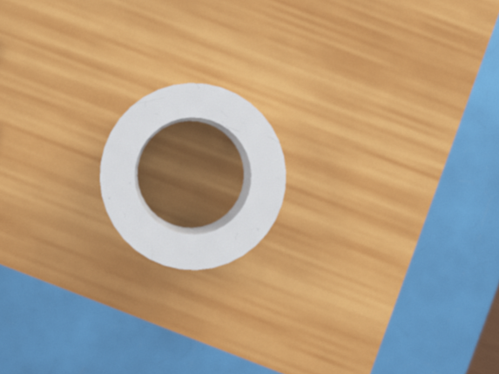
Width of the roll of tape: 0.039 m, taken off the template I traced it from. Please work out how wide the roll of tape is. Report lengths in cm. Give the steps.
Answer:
Real size = 3.9 cm (your figure)
There's nothing to calculate: the width is 3.9 cm.
